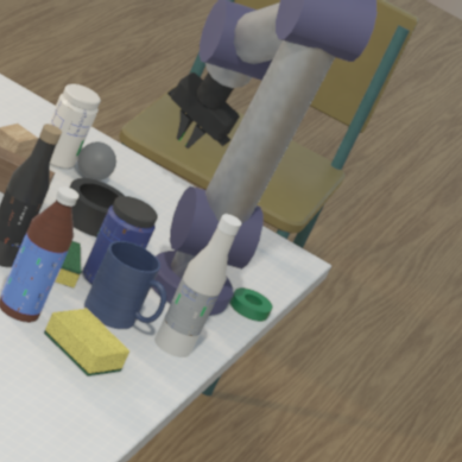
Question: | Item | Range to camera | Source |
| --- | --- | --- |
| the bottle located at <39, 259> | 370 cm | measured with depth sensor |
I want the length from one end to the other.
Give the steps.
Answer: Depth ≈ 370.0 cm, as given
Edges: (14, 319), (69, 189)
Size in pixels = √((69 - 14)² + (319 - 189)²) = 141 px
Focal length ≈ 2170 px
True size = depth · size in pixels / focal length = 370.0 · 141 / 2170 = 24.0 cm
